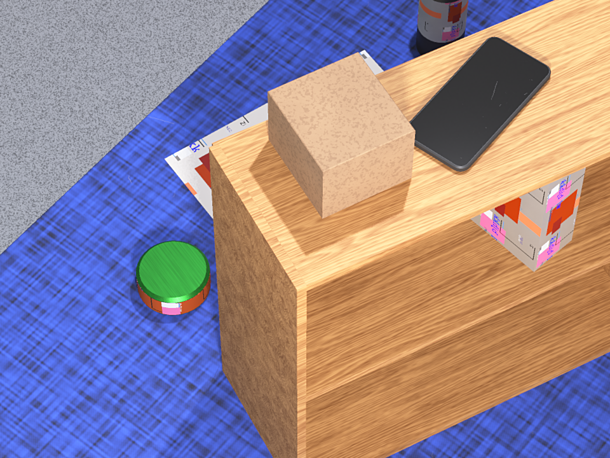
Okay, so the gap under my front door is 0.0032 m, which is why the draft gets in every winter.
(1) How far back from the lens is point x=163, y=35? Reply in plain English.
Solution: The camera is separated from point x=163, y=35 by 3.77 m.
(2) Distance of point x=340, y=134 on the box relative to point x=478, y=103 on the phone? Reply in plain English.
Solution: The direct distance between point x=478, y=103 on the phone and point x=340, y=134 on the box works out to 0.18 m.
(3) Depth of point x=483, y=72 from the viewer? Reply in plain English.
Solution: Point x=483, y=72 is at a depth of 2.04 m.
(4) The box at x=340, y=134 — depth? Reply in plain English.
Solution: The box at x=340, y=134 is at a depth of 1.91 m.
